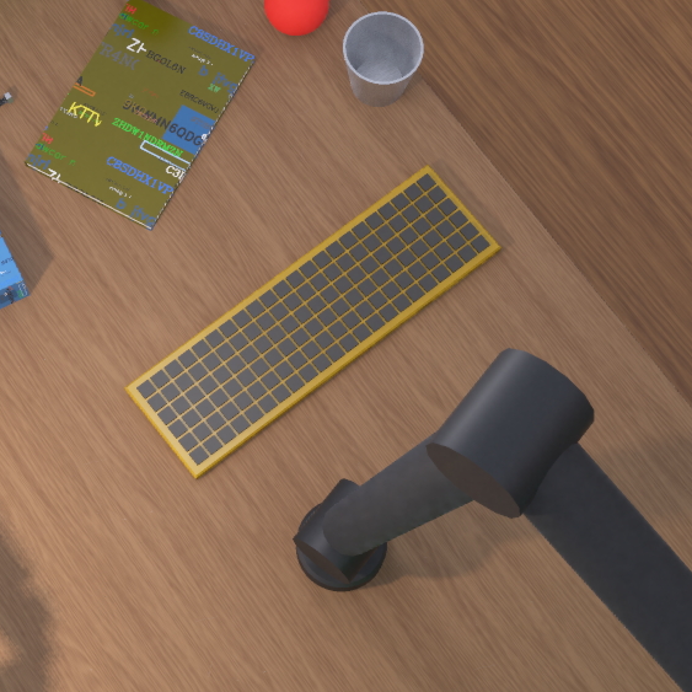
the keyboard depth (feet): 5.7
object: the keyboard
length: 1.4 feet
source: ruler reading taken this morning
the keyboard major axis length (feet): 1.4
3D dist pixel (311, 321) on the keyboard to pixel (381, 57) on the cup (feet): 1.1
